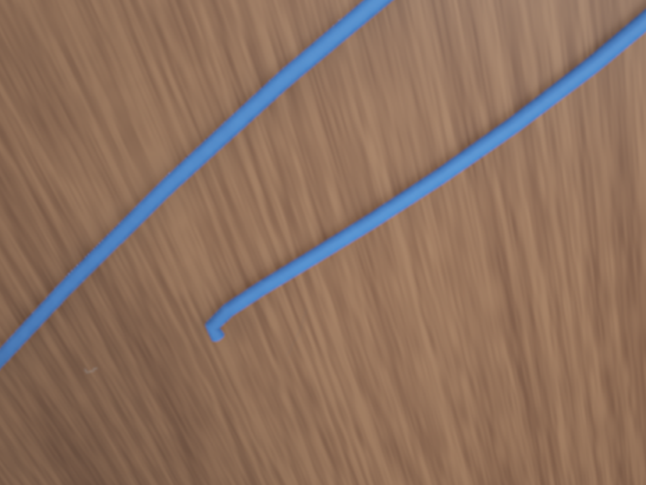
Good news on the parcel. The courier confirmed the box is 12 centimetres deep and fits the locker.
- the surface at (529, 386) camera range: 21.3 centimetres
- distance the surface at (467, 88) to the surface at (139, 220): 9.9 centimetres
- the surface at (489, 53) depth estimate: 16.2 centimetres
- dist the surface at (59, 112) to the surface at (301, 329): 9.6 centimetres
